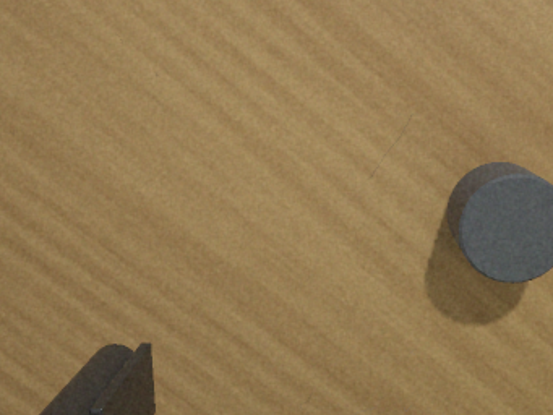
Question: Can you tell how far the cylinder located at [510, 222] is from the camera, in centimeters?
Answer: around 20.4 cm

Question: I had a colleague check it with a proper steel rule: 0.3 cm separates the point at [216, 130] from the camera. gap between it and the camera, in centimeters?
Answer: About 24 cm, going by the photo. Is 0.3 cm a typo?

